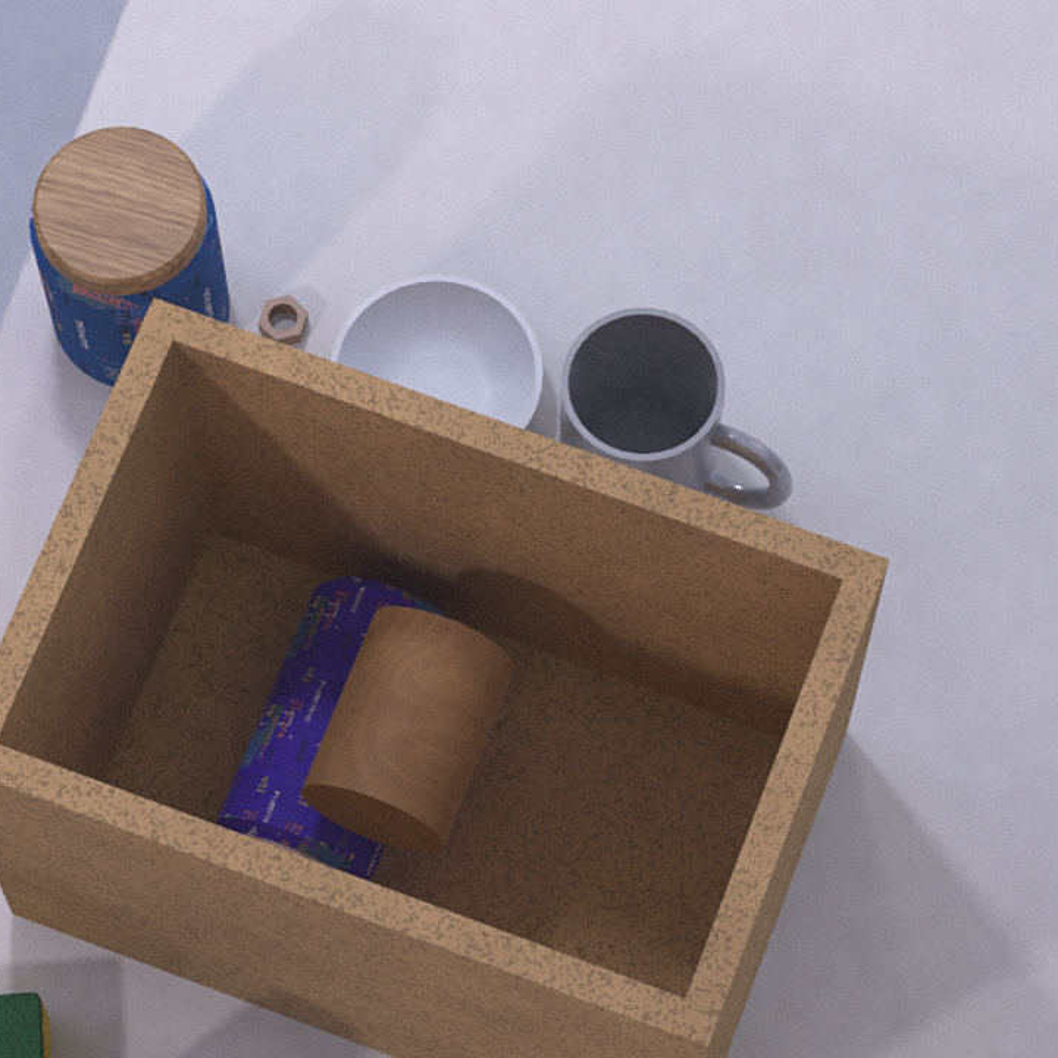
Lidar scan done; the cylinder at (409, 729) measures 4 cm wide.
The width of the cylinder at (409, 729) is 4 cm.
